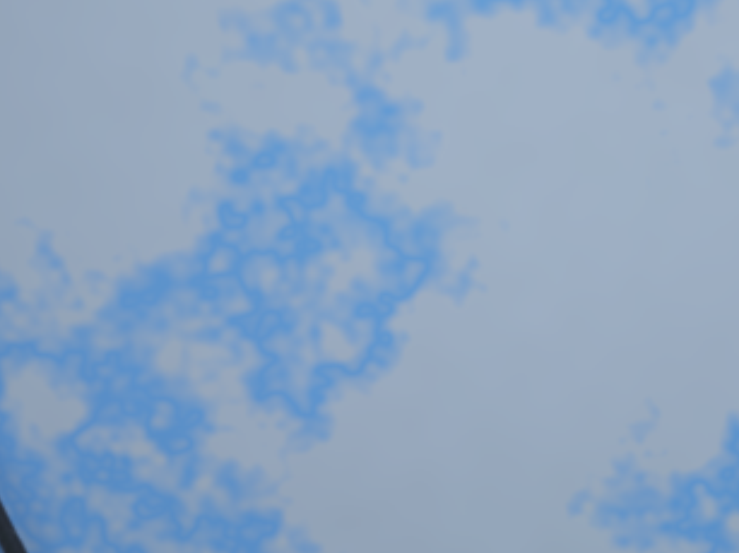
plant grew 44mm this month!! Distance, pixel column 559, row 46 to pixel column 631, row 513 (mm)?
approx 77mm
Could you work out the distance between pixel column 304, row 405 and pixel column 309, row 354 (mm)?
The distance is about 9mm.
